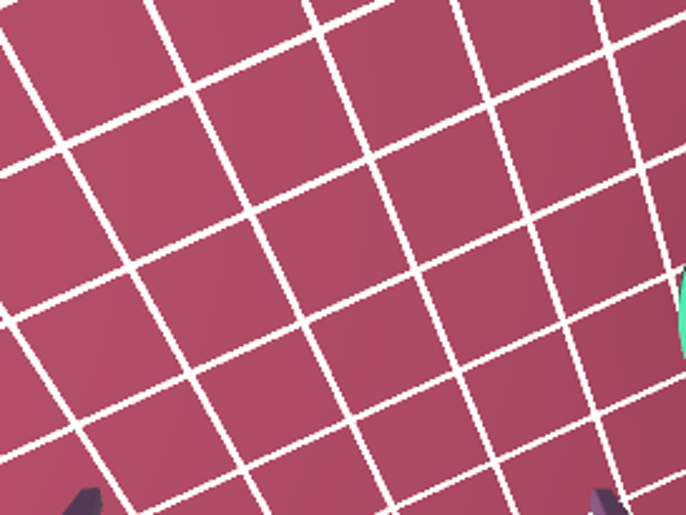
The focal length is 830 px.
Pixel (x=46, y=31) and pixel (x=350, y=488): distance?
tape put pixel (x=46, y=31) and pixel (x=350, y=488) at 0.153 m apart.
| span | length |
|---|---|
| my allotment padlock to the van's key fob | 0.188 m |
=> 0.153 m
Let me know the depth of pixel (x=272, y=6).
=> Around 0.207 m
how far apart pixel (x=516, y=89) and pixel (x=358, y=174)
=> Around 0.048 m
